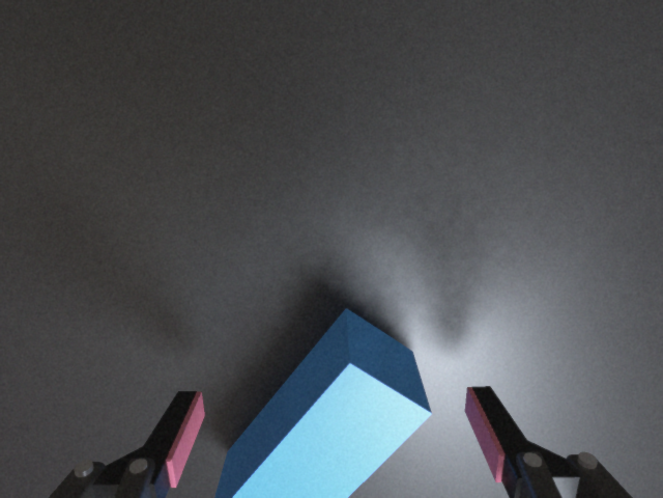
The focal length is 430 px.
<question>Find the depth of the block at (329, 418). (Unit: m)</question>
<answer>0.141</answer>
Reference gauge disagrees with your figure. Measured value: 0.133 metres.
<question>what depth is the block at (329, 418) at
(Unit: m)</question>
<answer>0.133</answer>
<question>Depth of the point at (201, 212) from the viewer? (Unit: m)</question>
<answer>0.144</answer>
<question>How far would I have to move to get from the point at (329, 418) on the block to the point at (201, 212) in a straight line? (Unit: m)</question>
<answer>0.078</answer>
